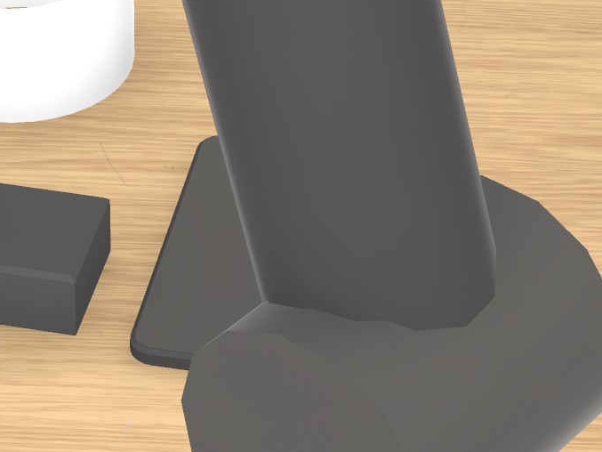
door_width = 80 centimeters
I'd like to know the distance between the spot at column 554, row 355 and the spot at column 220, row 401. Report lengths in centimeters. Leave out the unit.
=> 9.8
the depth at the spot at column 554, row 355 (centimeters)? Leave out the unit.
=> 77.6
